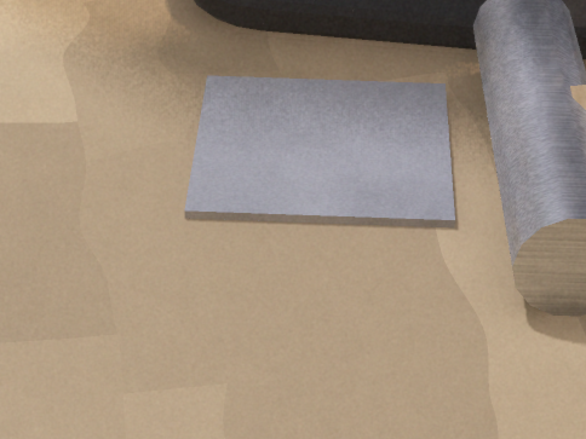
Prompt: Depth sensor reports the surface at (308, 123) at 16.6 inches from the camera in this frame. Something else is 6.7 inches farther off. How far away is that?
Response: It works out to 23.3 inches.

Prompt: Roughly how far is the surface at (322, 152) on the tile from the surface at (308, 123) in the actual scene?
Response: As the crow flies, the surface at (322, 152) on the tile to the surface at (308, 123) is 0.6 inches.

